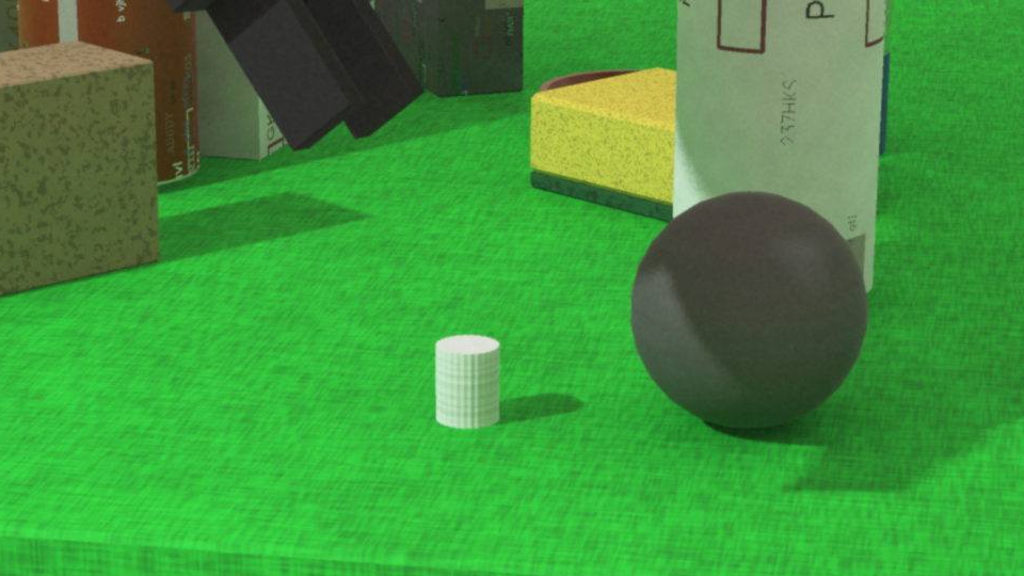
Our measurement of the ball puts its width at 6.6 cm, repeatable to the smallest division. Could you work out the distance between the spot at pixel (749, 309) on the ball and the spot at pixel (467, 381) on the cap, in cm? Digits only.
8.7
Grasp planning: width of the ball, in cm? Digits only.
6.6
